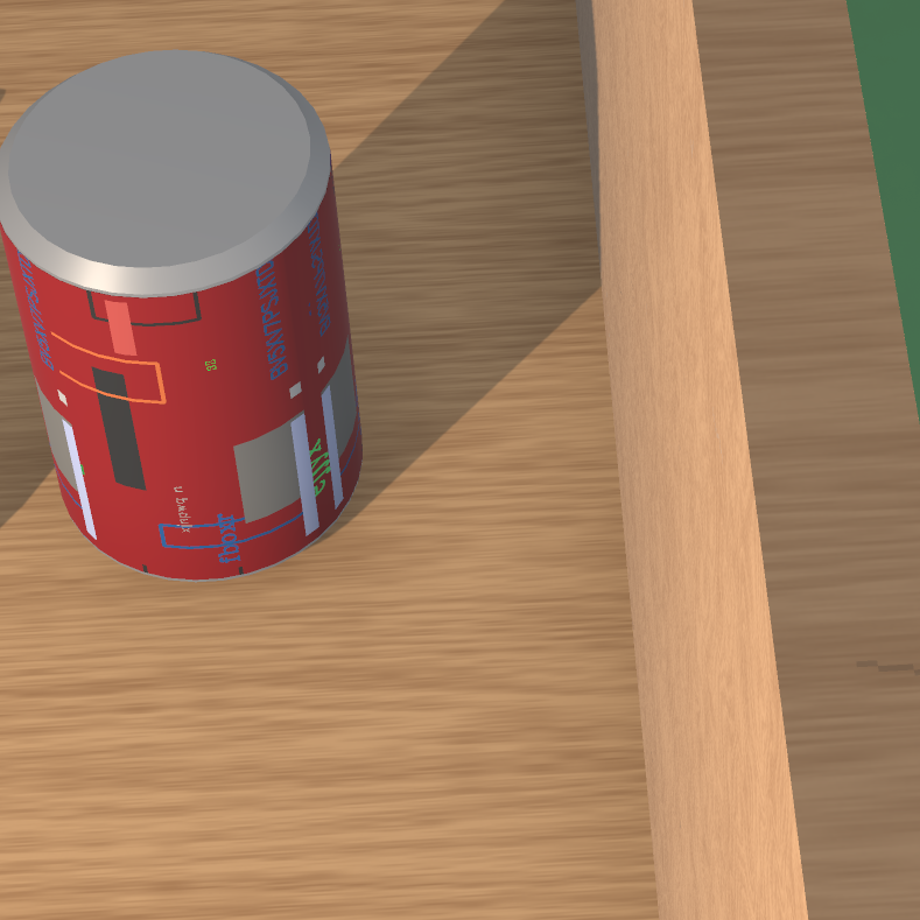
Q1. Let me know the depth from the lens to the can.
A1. Approx. 26.2 in

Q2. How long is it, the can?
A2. Approx. 5 in

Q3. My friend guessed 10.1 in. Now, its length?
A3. Approx. 5 in

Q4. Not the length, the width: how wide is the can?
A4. Approx. 2.9 in

